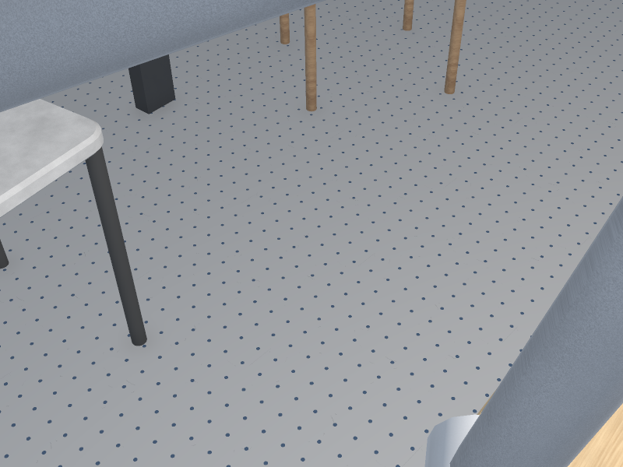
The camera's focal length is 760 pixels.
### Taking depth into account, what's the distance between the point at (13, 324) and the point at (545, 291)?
1022 mm.

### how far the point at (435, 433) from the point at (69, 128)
854 mm.

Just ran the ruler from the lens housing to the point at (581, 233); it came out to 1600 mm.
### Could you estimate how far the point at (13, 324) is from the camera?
1426 mm.

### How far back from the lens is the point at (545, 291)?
1475 mm.

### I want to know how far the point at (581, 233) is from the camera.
1600 mm.

